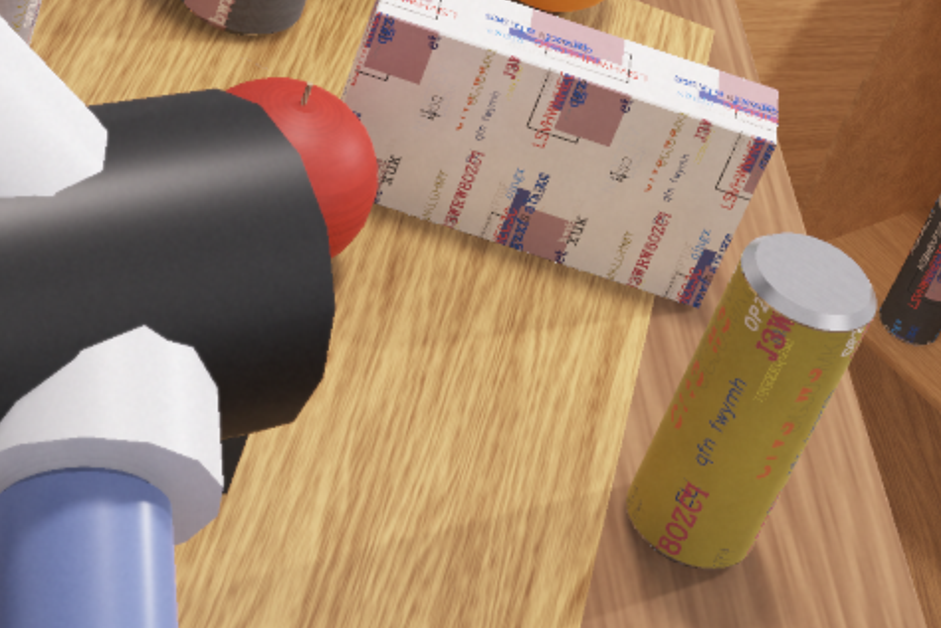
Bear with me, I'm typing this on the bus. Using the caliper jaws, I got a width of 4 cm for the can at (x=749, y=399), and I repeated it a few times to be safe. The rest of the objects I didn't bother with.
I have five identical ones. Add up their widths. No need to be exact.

It works out to 20 cm.

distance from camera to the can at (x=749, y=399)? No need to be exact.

82 cm.

